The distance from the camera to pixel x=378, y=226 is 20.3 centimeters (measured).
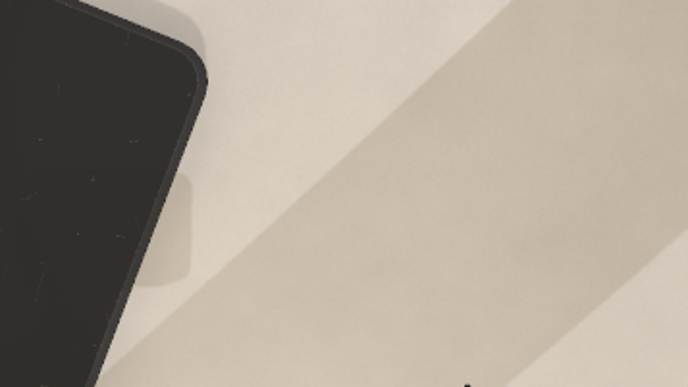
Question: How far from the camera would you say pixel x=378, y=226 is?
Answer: 20.3 centimeters.

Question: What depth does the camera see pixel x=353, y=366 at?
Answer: 21.1 centimeters.

